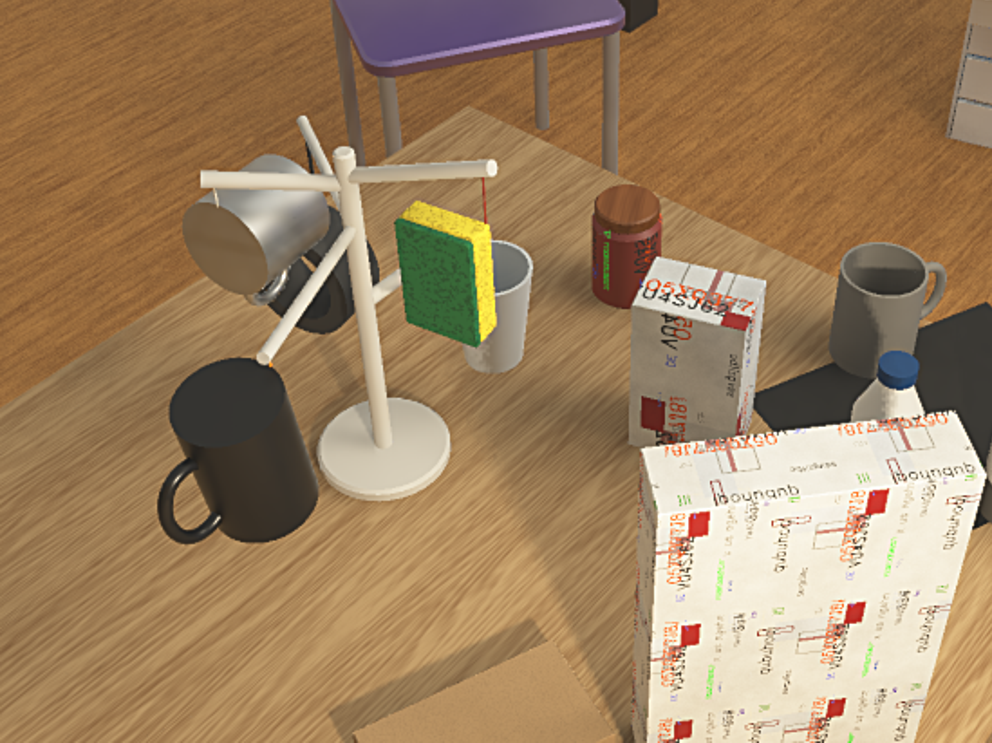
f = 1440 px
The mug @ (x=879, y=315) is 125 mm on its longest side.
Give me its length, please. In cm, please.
12.5
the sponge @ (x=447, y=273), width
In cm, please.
6.9
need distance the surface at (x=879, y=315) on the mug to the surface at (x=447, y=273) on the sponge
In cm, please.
44.1
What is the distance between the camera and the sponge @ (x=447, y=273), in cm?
103.6
